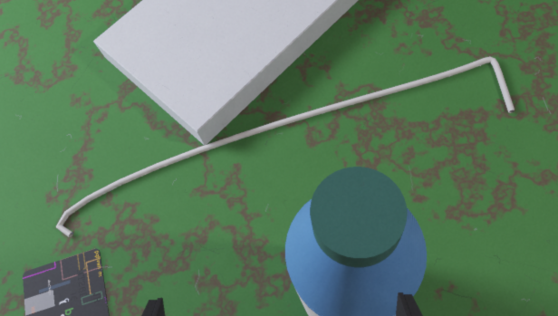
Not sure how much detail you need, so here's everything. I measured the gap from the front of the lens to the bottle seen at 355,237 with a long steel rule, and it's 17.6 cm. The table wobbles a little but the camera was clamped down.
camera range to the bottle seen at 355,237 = 17.6 cm
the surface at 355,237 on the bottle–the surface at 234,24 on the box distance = 29.9 cm
